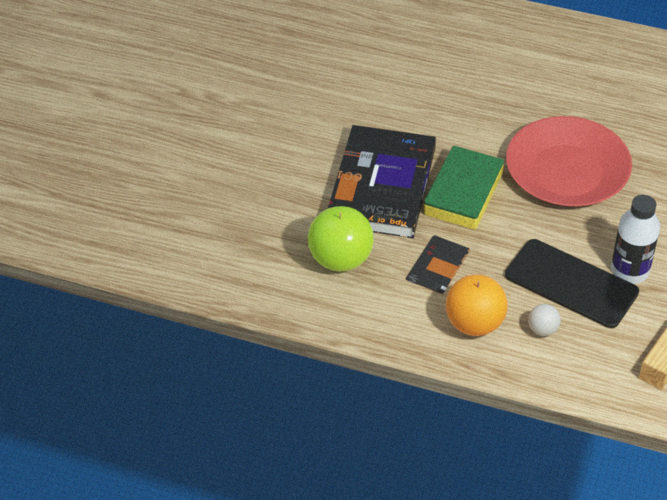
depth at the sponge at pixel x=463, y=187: 1.95 meters
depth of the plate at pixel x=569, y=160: 2.01 meters
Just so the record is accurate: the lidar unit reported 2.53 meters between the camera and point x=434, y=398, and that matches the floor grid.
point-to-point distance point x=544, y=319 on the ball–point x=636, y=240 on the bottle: 0.15 meters
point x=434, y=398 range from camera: 2.53 meters
